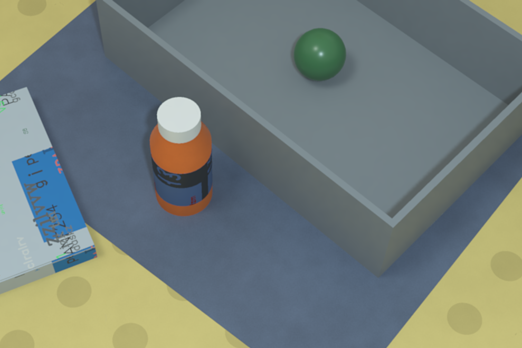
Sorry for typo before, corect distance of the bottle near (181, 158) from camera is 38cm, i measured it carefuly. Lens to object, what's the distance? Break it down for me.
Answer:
Depth = 38.0 cm (given)
So the depth is 38.0 cm.
